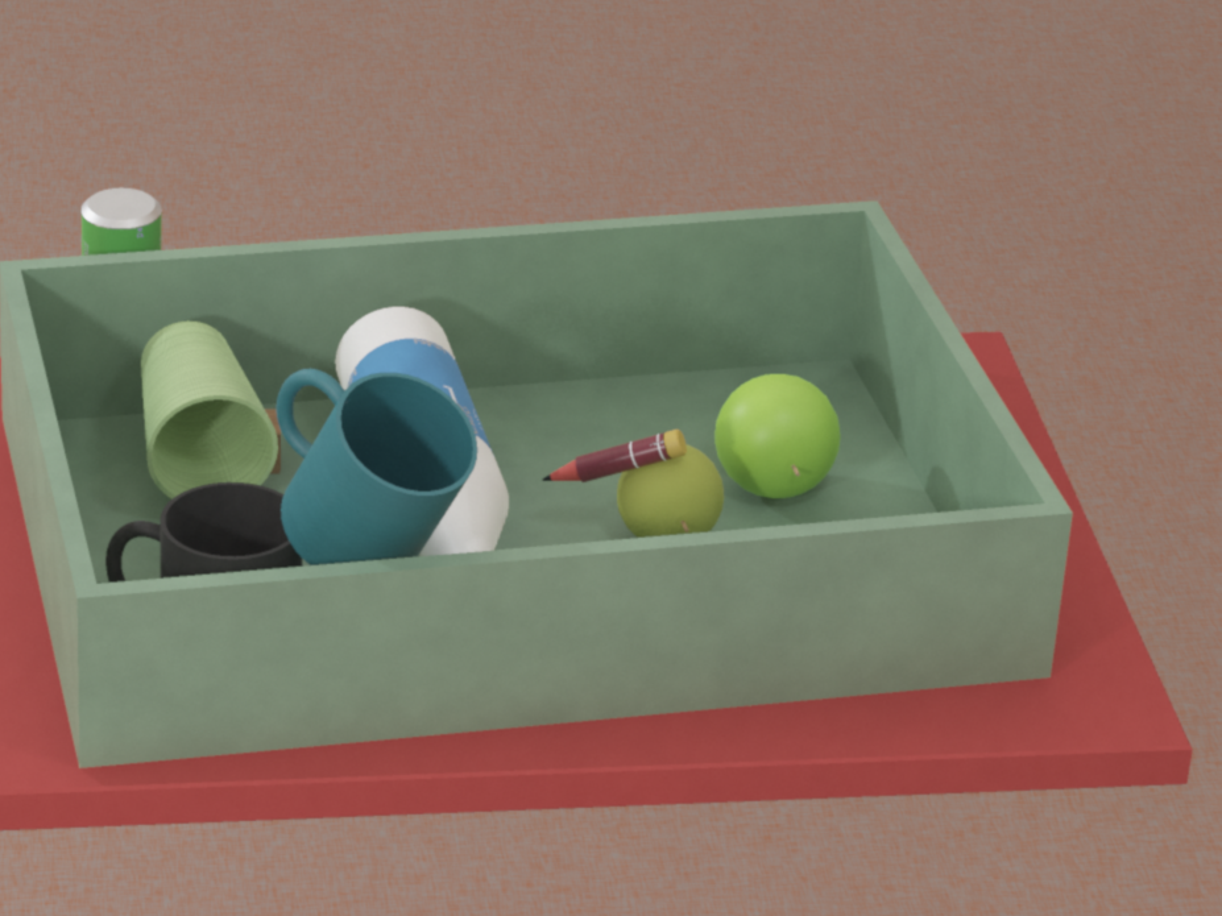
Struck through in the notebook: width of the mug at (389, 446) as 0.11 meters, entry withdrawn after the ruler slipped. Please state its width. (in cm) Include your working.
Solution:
Depth: about 239.0 cm
Edges: (299, 467), (477, 460)
Size in the image = sqrt((477 - 299)^2 + (467 - 460)^2) = 178 px
Focal length: about 4060 px
Actual size = depth * size in the image / focal length = 239.0 * 178 / 4060 = 10.5 cm
